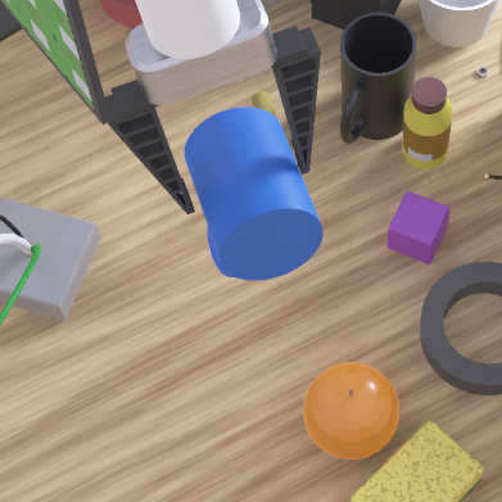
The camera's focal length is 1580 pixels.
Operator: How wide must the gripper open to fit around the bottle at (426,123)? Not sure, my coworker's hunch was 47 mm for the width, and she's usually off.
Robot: 40 mm
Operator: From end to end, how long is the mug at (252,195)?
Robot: 122 mm
